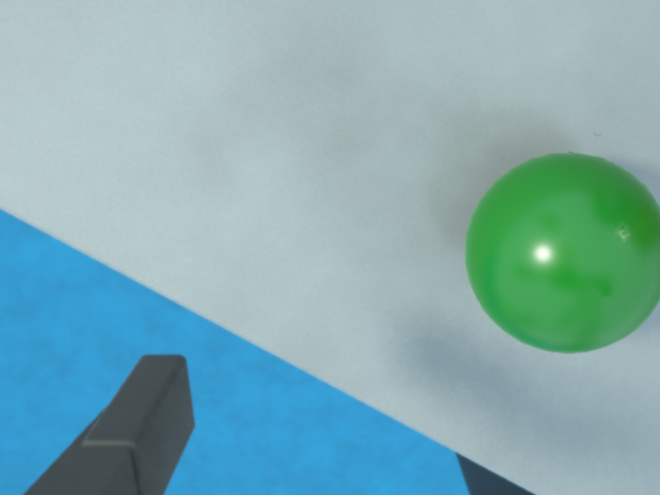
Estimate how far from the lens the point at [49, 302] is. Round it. about 117 centimeters
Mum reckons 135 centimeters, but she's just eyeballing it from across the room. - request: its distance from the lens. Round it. about 117 centimeters
